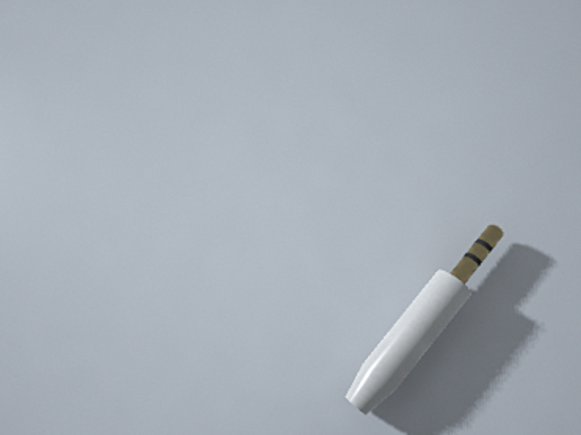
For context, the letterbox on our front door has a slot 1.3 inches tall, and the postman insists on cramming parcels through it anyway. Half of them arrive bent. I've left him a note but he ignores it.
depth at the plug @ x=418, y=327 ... 3.4 inches
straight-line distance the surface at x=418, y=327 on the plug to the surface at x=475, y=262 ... 0.7 inches
